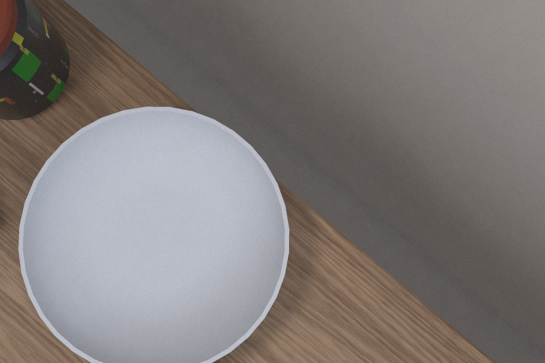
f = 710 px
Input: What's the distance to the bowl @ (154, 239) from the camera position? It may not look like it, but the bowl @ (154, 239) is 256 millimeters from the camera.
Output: 256 millimeters
